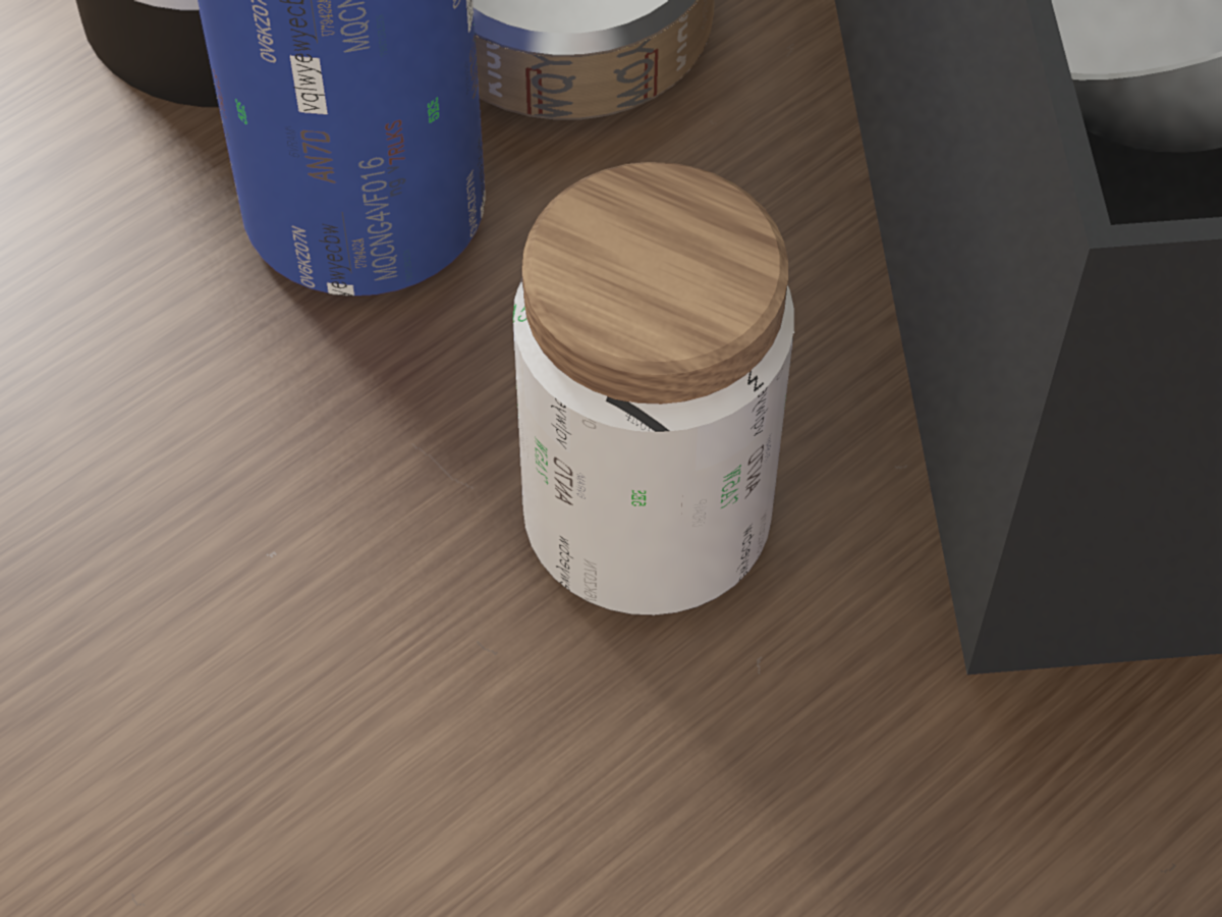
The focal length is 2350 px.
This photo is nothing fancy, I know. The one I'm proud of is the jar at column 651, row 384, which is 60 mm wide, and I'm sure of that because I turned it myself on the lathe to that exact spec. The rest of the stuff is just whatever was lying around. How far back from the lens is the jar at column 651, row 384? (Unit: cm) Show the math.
Physical size ≈ 6.0 cm (from the question)
Edge pixels: (517, 388), (786, 388)
Size in the image = 786 - 517 = 269 px
Depth = focal length * physical size / size in the image = 2350 * 6.0 / 269 = 52.4 cm
